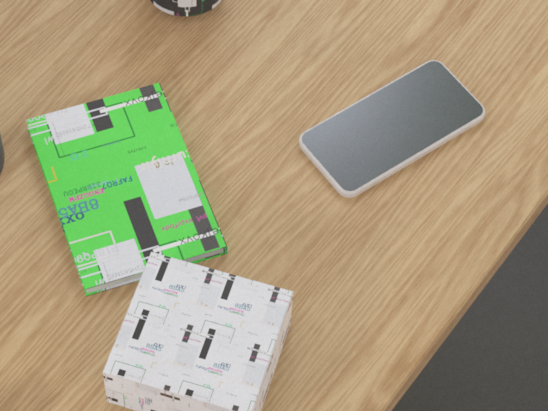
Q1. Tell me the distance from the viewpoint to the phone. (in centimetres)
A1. 125.1

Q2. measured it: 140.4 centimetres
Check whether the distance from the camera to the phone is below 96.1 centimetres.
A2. nope

